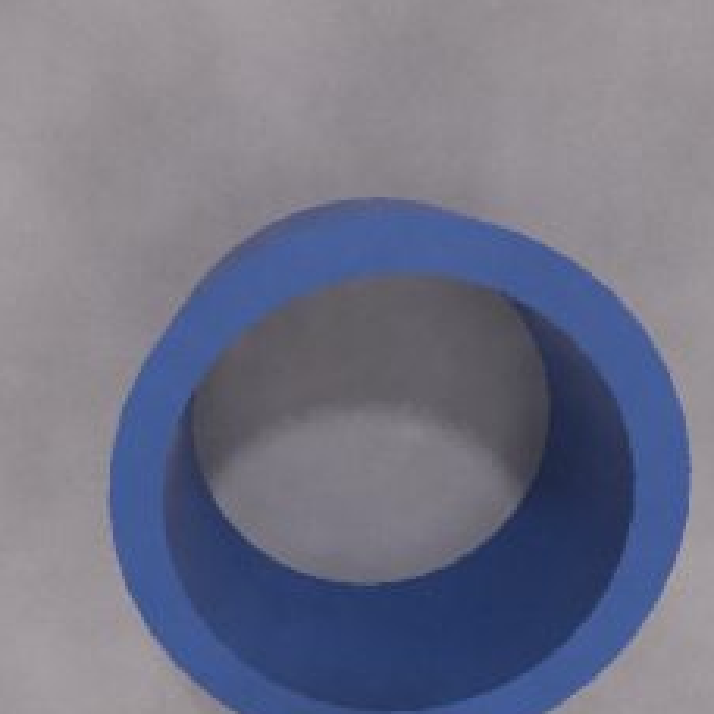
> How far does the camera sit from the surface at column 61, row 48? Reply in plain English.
16.9 centimetres, roughly.
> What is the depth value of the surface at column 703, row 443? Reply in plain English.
Approximately 19.7 centimetres.
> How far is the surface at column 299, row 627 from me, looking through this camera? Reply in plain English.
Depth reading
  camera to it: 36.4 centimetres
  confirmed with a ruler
According to the information above, 36.4 centimetres.
